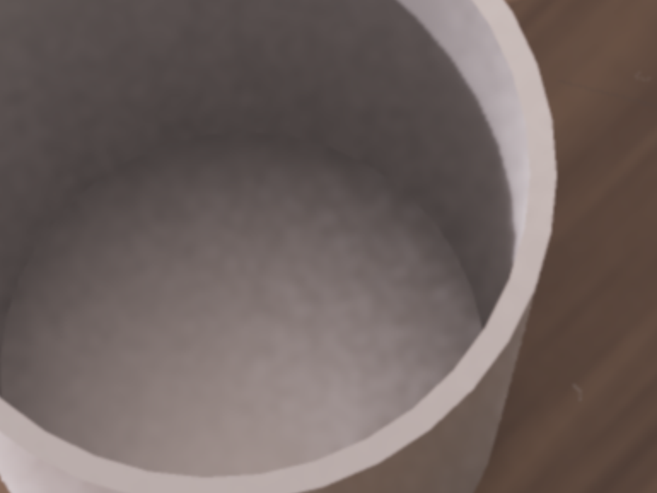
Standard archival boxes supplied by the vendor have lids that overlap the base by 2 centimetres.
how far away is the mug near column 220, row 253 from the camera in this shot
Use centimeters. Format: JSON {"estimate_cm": 45}
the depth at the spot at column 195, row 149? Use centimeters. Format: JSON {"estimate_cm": 46}
